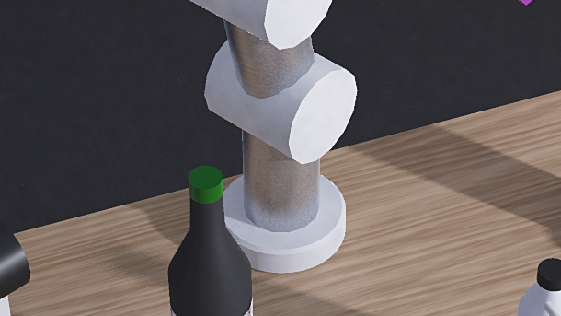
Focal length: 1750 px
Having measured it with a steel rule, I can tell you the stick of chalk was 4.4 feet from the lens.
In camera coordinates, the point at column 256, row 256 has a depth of 6 feet.
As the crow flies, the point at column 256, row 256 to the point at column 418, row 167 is 0.8 feet.
